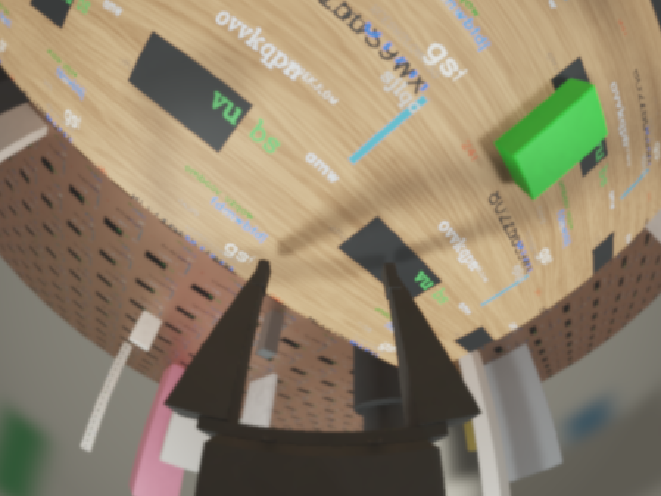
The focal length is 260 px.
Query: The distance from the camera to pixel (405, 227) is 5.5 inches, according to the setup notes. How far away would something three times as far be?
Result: 16.5 inches
